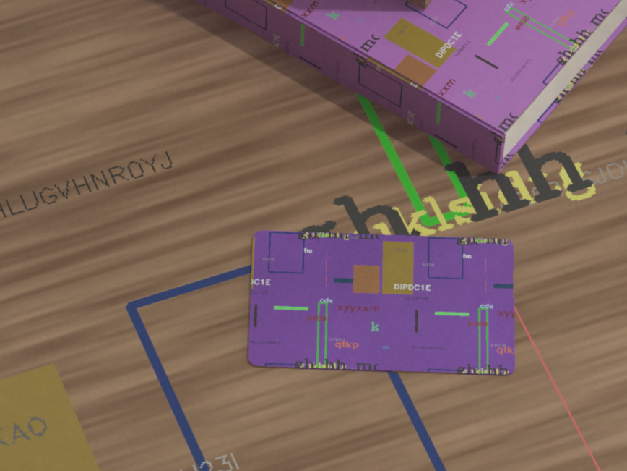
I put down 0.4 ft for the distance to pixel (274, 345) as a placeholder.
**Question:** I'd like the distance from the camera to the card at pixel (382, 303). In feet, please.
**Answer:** 4.1

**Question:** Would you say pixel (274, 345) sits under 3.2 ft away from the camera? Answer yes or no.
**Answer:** No

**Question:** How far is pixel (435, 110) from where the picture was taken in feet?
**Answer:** 4.2

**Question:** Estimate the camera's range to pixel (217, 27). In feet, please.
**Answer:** 4.3

